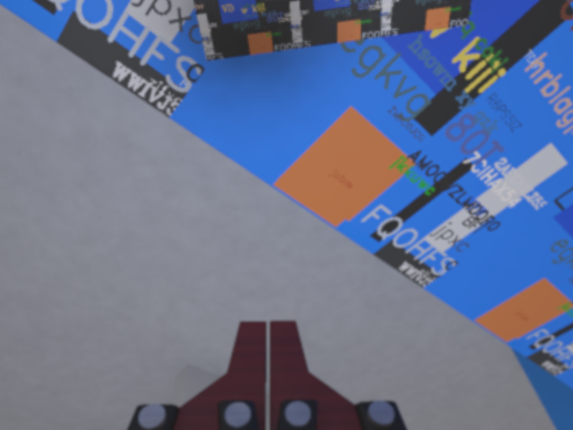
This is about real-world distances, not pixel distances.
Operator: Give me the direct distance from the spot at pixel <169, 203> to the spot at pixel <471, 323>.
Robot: ~140.1 centimeters
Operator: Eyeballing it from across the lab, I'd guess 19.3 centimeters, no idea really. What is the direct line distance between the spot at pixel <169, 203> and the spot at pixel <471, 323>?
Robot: ~140.1 centimeters
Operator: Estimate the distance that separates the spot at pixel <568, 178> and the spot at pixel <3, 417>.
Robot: ~253.3 centimeters
